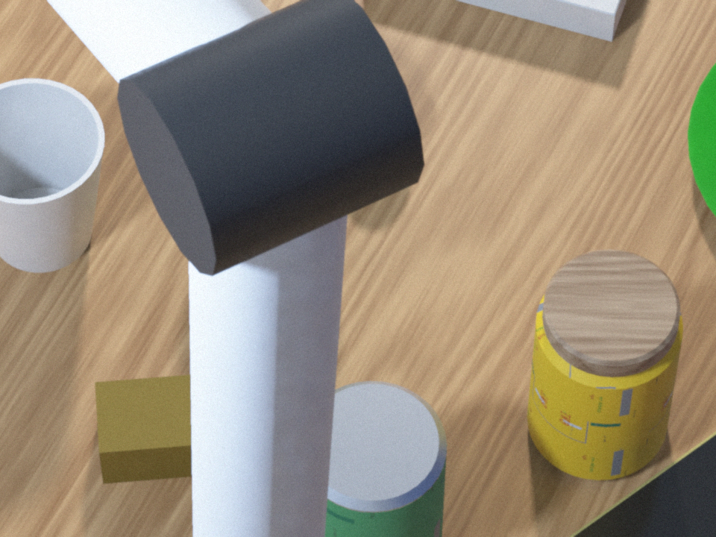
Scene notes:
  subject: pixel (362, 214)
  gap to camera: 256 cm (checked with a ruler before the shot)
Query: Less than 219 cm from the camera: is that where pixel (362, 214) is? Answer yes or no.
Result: no
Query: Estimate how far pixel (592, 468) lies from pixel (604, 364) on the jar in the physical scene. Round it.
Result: 14 cm
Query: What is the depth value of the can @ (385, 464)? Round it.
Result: 227 cm
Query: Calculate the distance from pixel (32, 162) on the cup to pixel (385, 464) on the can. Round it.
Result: 43 cm
